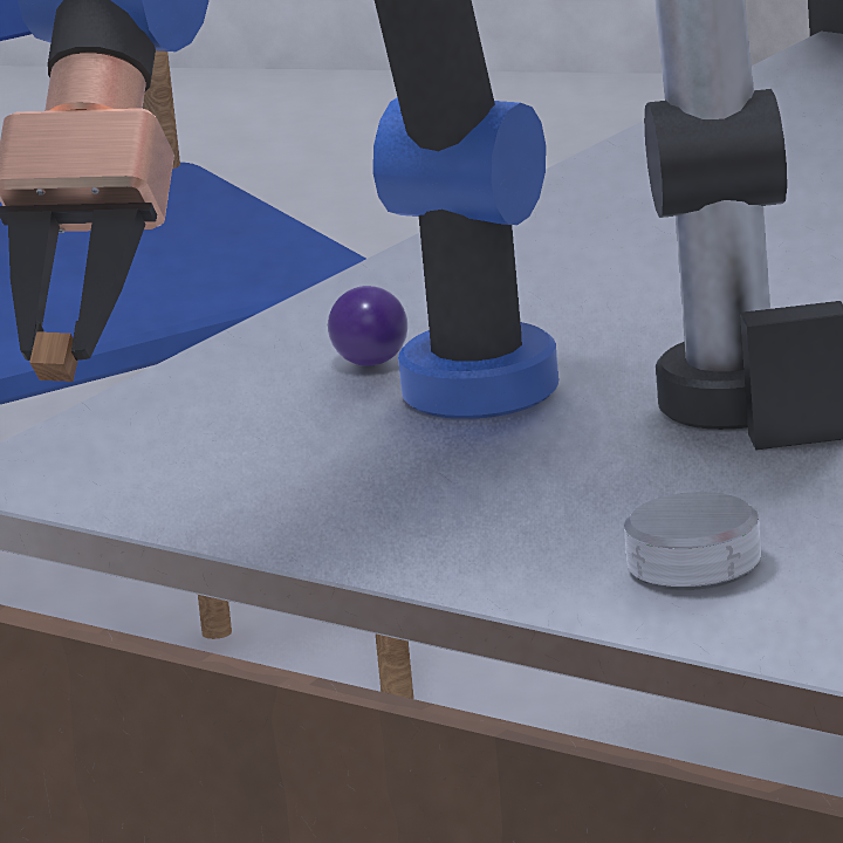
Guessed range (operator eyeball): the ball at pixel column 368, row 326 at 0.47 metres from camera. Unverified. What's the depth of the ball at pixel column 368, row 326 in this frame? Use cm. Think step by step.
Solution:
Real size ≈ 5.6 cm
Opposite edges: (328, 326), (408, 326)
Size in pixels = 408 − 328 = 80 px
Focal length ≈ 5100 px
Depth = focal length × real size / size in pixels = 5100 × 5.6 / 80 = 357.0 cm
